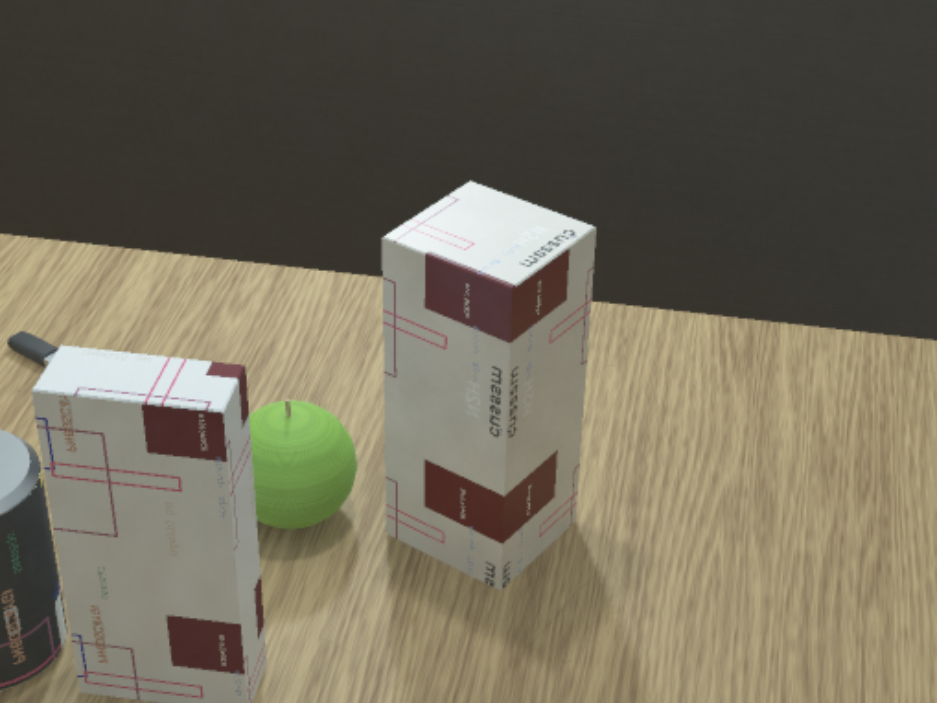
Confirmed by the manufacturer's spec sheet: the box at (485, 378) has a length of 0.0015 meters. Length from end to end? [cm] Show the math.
0.0015 meters can't be right, so I'll go by the picture.
Depth: about 86.2 cm
Edge pixels: (465, 570), (492, 190)
Size in the image = sqrt((492 - 465)^2 + (570 - 190)^2) = 381 px
Focal length: about 1720 px
Real size = depth * size in the image / focal length = 86.2 * 381 / 1720 = 19.1 cm
